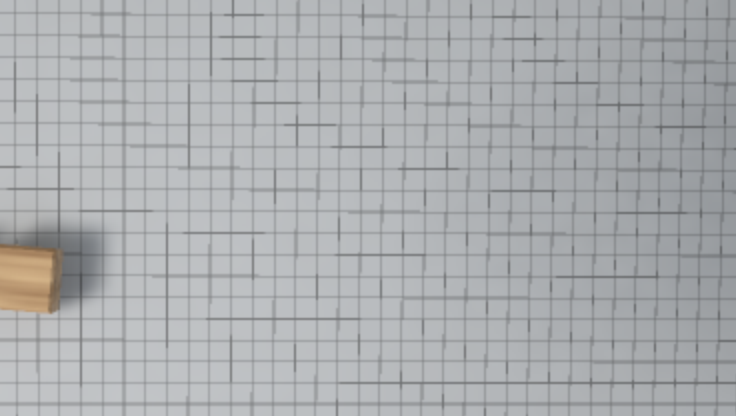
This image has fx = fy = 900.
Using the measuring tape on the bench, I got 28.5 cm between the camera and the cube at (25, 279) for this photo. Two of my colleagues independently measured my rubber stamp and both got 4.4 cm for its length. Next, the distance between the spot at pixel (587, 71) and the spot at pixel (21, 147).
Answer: 20.6 cm
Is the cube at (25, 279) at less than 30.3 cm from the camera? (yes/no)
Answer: yes
